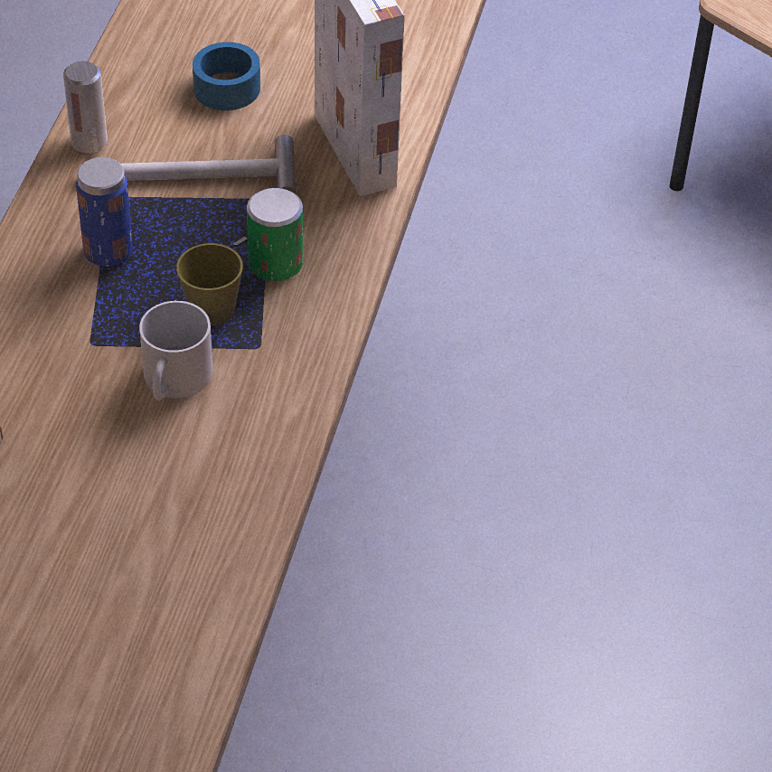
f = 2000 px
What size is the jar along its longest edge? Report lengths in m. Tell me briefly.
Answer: It's 0.15 metres long.
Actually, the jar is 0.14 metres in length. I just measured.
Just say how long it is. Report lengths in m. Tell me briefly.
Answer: It's 0.14 metres, as stated.
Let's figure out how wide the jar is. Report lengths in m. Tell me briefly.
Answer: 0.06 metres wide.
